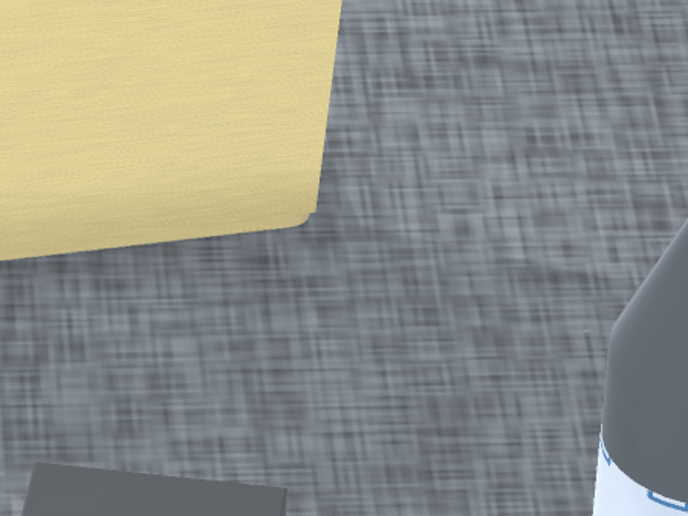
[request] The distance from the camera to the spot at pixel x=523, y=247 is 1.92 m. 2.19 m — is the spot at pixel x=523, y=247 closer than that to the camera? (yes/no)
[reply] yes
